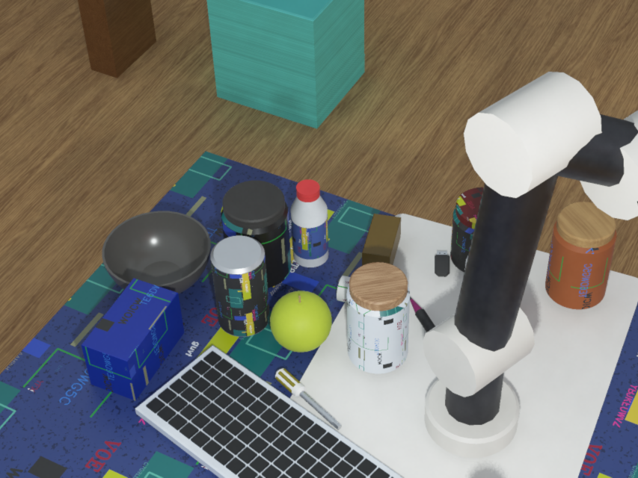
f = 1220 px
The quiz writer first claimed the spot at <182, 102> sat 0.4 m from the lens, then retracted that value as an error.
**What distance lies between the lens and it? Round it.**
3.1 m

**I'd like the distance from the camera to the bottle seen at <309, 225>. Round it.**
1.6 m

